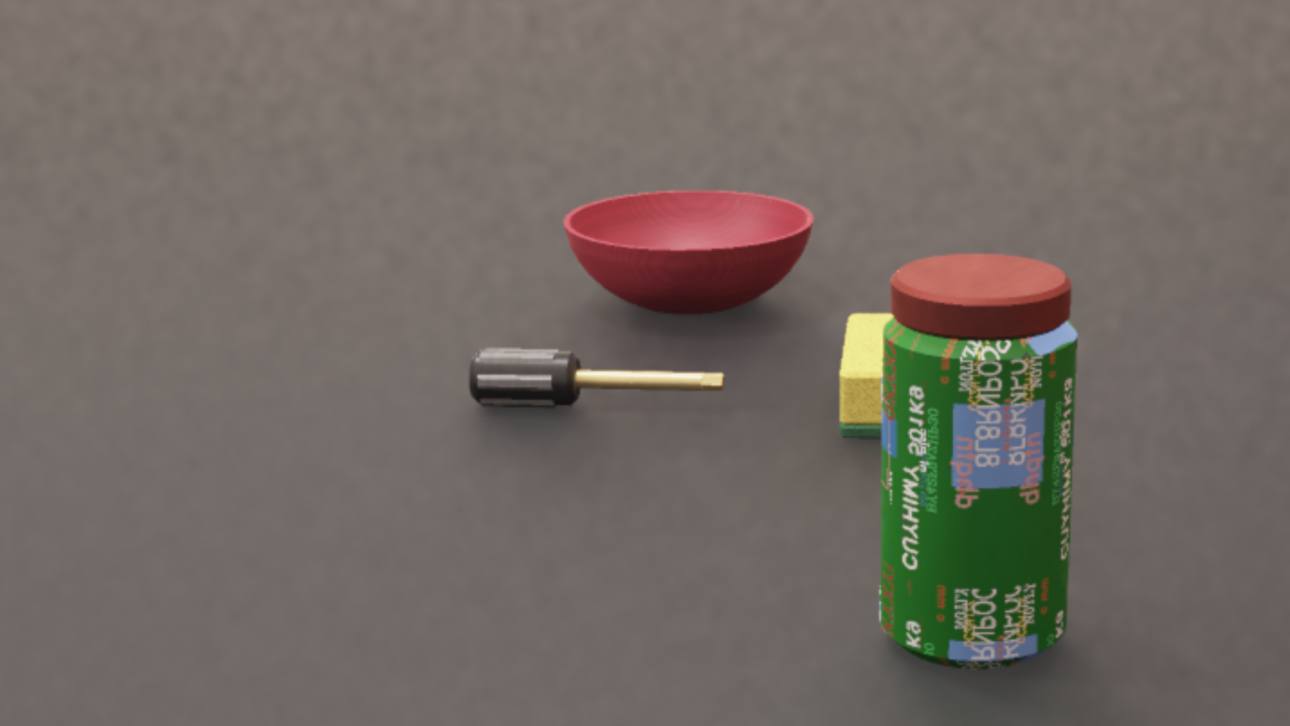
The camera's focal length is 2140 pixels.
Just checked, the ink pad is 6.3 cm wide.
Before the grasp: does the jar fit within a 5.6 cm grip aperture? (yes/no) no
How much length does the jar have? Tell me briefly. Around 14.4 cm, longest side.
